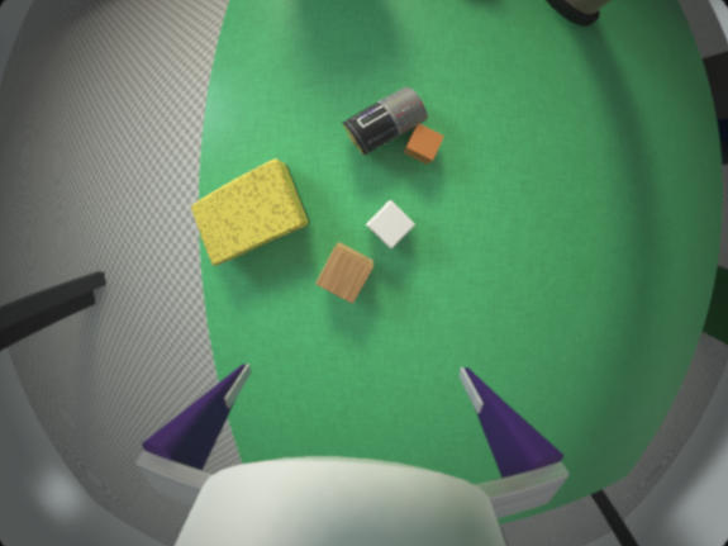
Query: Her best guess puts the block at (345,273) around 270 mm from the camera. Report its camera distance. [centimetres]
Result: 21.4 cm.
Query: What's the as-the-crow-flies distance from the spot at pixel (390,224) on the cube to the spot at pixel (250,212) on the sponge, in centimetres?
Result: 11.1 cm.
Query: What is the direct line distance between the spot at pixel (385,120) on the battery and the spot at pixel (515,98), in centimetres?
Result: 14.2 cm.
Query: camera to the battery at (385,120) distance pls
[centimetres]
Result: 18.8 cm.
